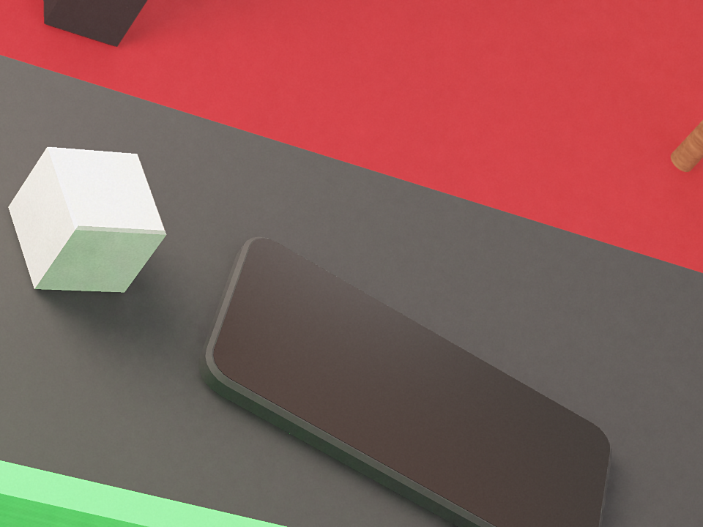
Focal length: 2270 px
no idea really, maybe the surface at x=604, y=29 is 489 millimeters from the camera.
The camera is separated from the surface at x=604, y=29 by 2581 millimeters.
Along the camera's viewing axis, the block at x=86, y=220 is 699 millimeters out.
